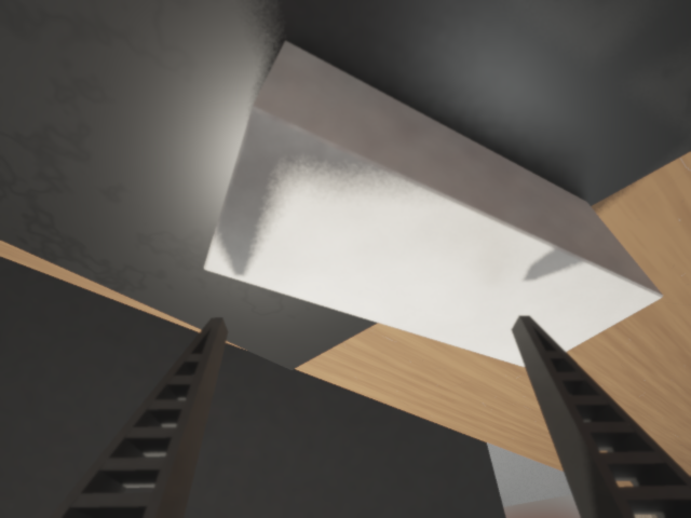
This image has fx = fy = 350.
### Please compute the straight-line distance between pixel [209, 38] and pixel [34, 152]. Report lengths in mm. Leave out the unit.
106

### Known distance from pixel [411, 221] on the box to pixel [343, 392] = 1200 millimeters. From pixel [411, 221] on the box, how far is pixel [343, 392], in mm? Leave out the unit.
1200

